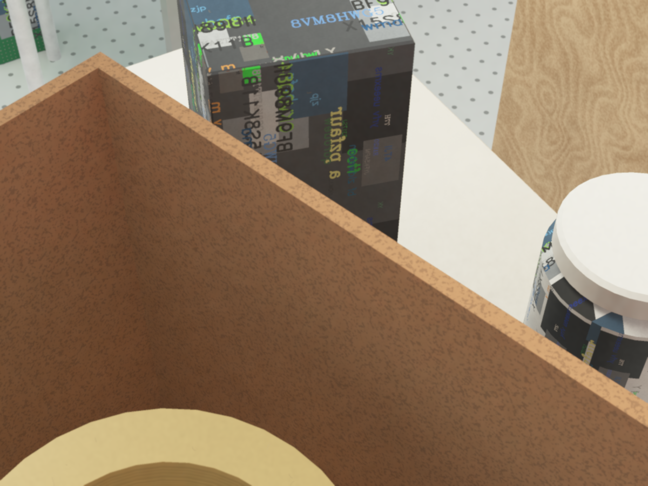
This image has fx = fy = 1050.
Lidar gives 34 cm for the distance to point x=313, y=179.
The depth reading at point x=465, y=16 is 202 cm.
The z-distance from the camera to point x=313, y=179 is 34 cm.
